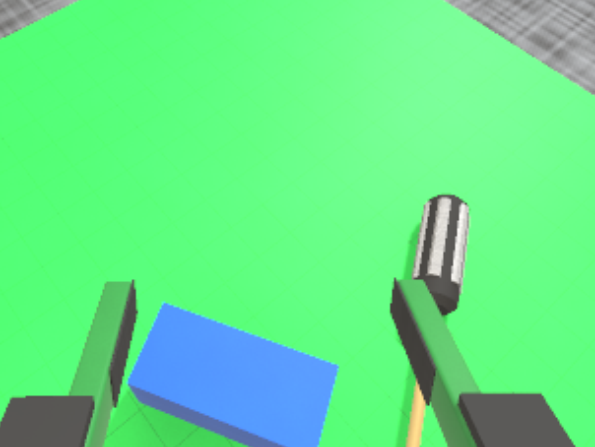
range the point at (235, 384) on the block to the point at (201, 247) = 7 cm
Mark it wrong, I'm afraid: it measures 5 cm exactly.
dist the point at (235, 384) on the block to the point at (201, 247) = 5 cm
